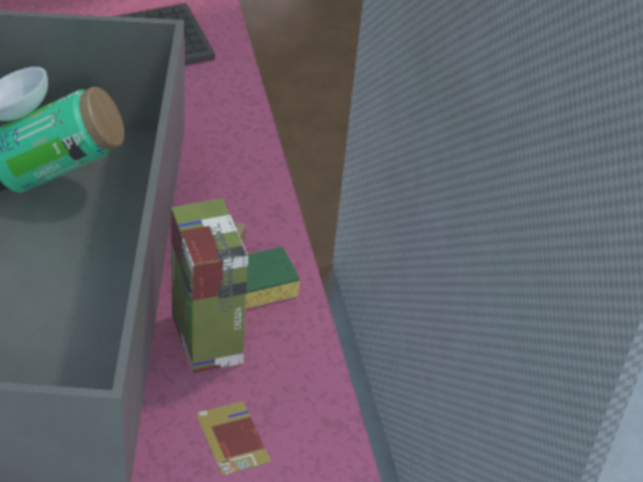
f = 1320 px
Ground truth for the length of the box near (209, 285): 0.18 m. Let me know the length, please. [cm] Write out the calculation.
Real span = 18.0 cm (from the question)
Answer: 18.0 cm
